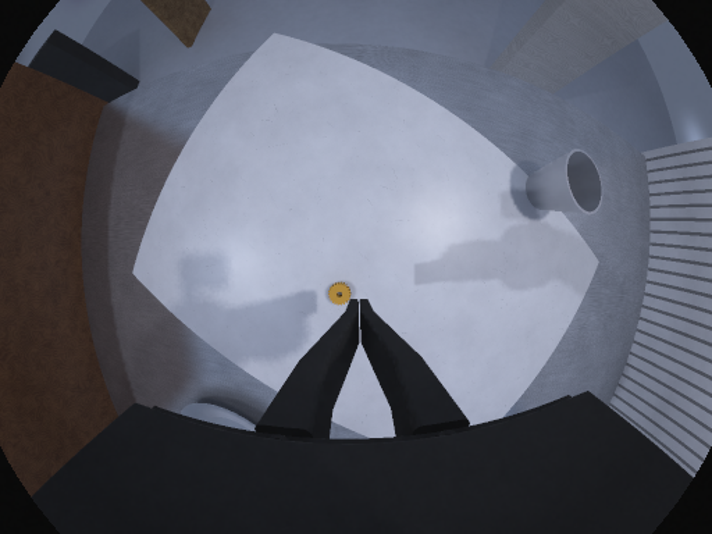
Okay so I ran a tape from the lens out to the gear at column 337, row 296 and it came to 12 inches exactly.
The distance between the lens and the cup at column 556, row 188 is 8.7 inches.
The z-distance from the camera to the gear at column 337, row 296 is 12 inches.
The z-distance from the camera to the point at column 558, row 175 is 8.4 inches.
